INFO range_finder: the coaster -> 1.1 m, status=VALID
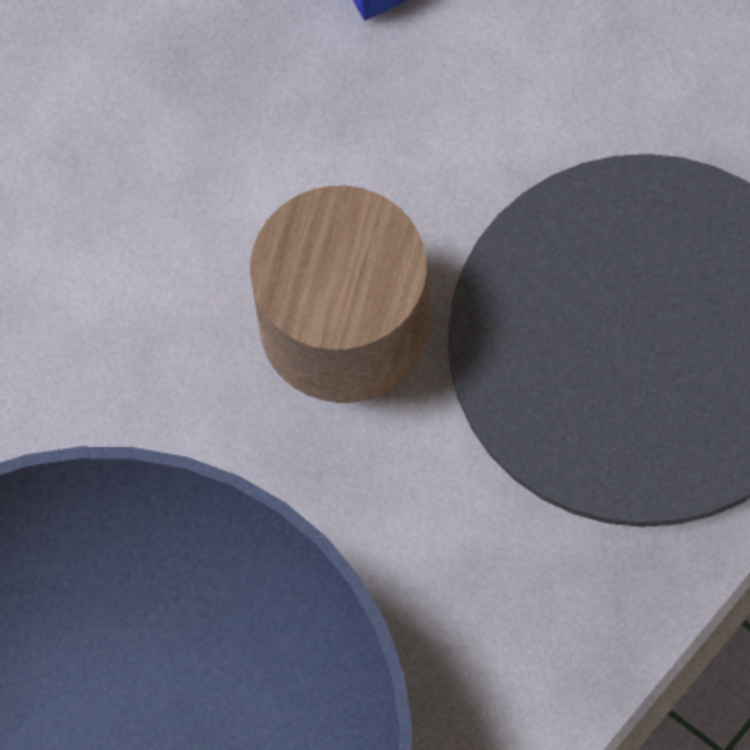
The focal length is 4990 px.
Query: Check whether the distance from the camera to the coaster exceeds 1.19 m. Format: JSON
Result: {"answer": false}
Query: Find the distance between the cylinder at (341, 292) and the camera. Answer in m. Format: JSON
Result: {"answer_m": 1.07}
